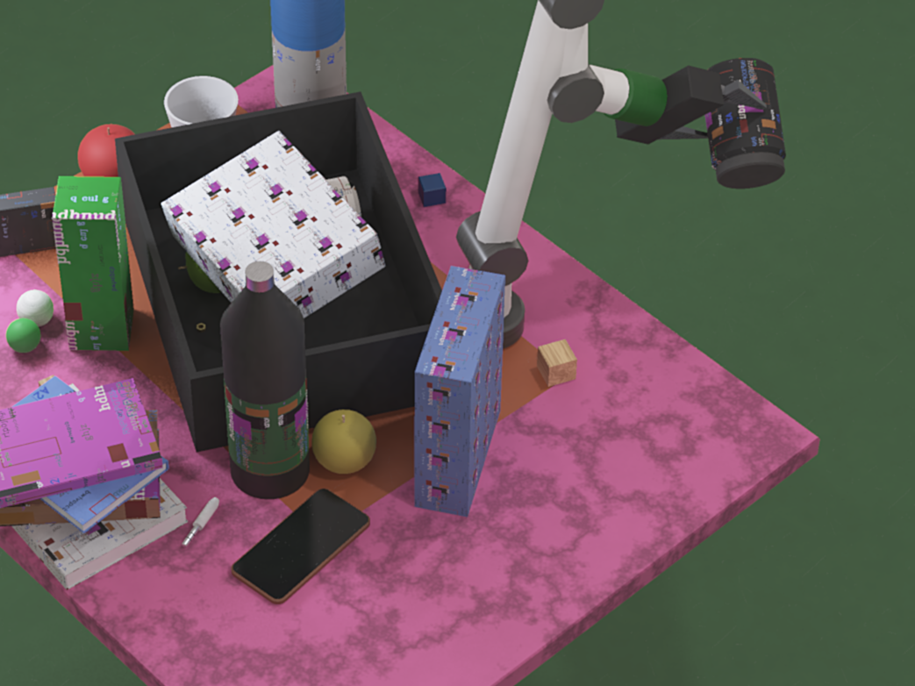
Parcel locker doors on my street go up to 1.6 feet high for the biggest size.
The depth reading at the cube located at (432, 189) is 11.1 feet.
